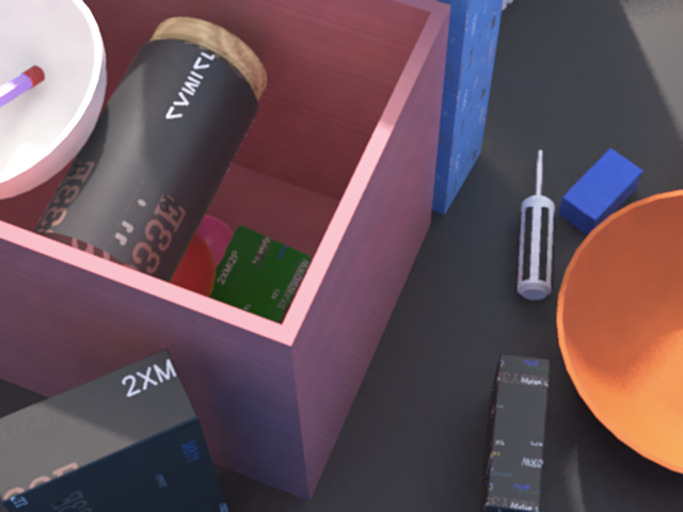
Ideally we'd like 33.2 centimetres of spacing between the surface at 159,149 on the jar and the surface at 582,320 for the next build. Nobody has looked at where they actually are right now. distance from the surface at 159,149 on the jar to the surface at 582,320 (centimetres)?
28.2 centimetres.

